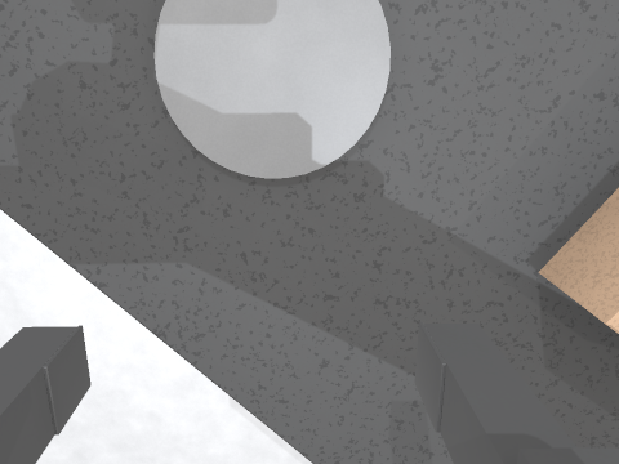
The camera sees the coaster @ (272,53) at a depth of 162 mm.
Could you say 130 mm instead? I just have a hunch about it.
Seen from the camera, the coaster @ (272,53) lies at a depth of 162 mm.
